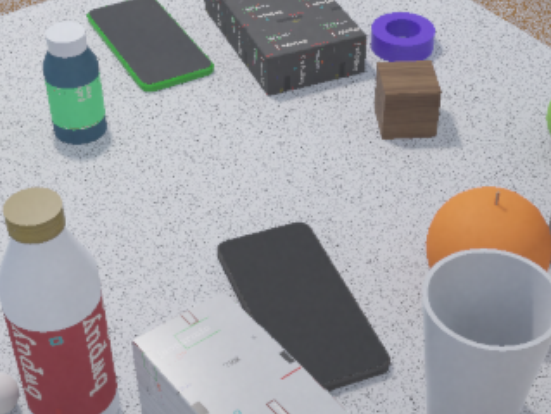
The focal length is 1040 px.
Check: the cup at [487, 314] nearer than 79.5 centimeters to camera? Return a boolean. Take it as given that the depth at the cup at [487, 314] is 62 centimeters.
true
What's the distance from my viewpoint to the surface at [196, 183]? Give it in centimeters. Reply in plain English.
Depth: 80.1 centimeters.
